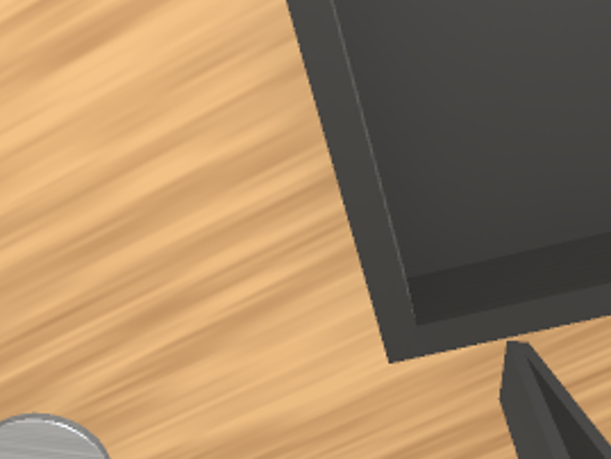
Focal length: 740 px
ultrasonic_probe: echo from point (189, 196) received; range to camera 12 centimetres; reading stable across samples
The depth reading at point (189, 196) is 12 centimetres.
